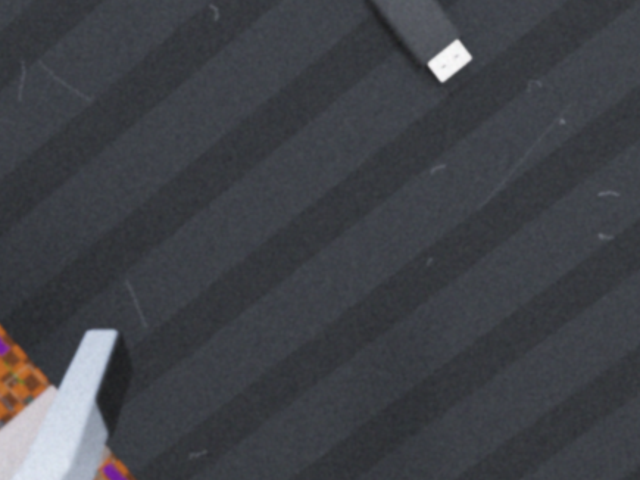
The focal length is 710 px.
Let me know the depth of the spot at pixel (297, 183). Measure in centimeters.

29.2 centimeters

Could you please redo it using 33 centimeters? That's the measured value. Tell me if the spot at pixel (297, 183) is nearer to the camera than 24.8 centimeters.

No

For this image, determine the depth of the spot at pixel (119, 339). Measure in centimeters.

14.6 centimeters

